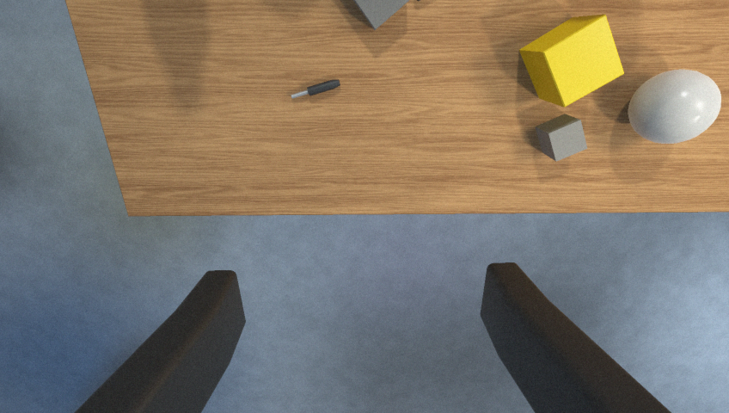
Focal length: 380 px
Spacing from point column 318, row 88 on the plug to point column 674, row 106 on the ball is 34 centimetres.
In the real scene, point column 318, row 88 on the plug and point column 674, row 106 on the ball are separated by 34 centimetres, point to point.
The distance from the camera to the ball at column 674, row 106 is 34.8 centimetres.
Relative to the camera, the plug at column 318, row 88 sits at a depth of 39.3 centimetres.
